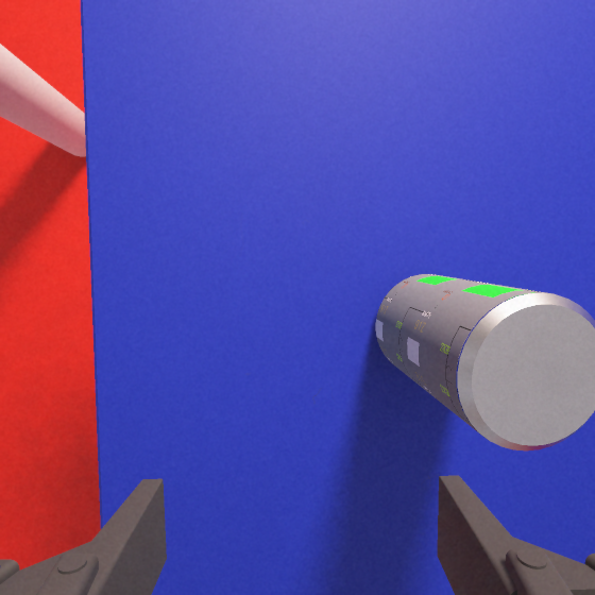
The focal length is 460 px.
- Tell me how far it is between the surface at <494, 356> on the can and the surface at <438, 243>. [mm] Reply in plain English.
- Between the surface at <494, 356> on the can and the surface at <438, 243>, the distance is 133 millimetres.
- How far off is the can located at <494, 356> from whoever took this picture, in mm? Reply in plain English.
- The camera sees the can located at <494, 356> at a depth of 180 millimetres.
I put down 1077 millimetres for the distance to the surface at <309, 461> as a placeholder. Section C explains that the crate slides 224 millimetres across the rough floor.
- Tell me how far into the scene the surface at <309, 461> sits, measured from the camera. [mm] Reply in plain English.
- The camera is separated from the surface at <309, 461> by 305 millimetres.
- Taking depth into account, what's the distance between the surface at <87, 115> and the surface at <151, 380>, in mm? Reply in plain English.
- The surface at <87, 115> and the surface at <151, 380> are 161 millimetres apart.
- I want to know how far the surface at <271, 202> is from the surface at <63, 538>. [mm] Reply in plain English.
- The Euclidean distance from the surface at <271, 202> to the surface at <63, 538> measures 1217 millimetres.
